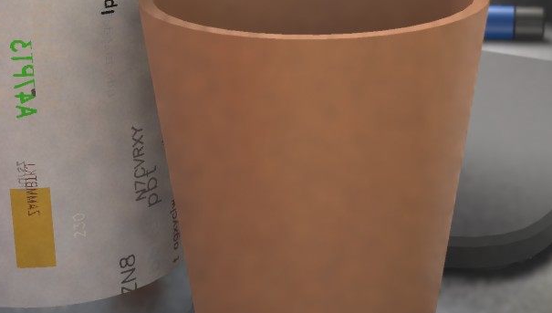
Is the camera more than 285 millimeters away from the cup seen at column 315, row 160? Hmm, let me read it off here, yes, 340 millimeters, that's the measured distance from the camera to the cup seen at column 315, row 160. Yes
